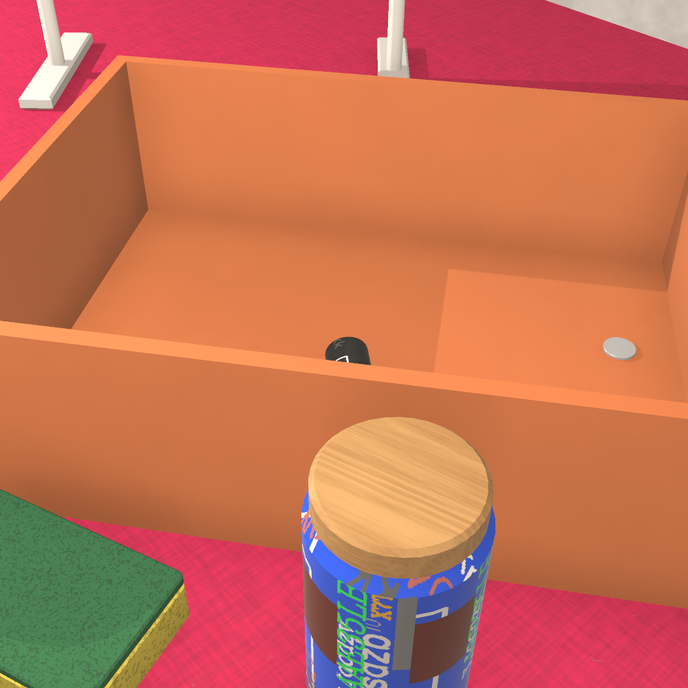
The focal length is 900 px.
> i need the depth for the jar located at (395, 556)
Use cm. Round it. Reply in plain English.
The z-distance from the camera to the jar located at (395, 556) is 29 centimeters.
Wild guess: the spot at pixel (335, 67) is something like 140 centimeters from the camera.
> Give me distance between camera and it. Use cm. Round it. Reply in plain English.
The spot at pixel (335, 67) sits 91 centimeters from the camera.
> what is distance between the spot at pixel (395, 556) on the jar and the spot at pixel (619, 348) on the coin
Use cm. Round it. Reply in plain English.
The distance from the spot at pixel (395, 556) on the jar to the spot at pixel (619, 348) on the coin is 33 centimeters.
